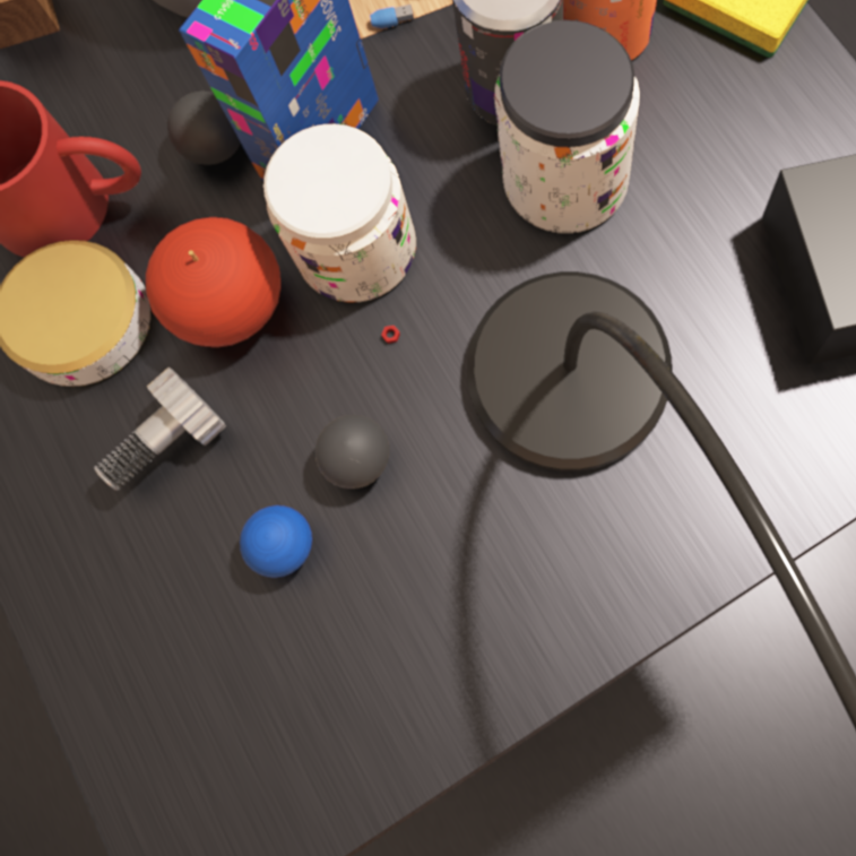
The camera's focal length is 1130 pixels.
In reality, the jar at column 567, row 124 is 7.7 centimetres wide.
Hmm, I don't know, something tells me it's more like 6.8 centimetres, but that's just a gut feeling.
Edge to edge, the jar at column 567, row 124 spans 7.7 centimetres.
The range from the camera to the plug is 77.6 centimetres.
